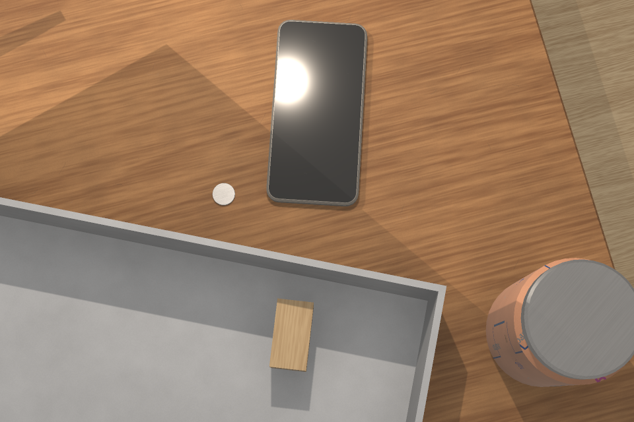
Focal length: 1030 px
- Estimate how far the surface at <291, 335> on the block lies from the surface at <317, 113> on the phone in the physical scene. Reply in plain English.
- About 18.5 cm.
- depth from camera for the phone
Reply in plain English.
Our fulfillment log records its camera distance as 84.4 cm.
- It's 84.4 cm away.
